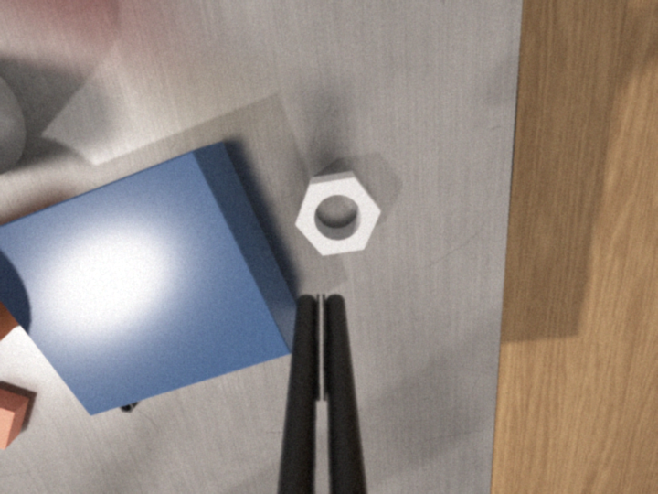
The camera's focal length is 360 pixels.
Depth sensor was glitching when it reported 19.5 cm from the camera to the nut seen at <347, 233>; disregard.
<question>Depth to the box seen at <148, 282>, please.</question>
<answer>approximately 17.1 cm</answer>
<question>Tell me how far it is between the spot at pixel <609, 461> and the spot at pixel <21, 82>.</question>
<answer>approximately 170.7 cm</answer>
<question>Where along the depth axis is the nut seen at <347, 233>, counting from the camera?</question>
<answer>approximately 19.7 cm</answer>
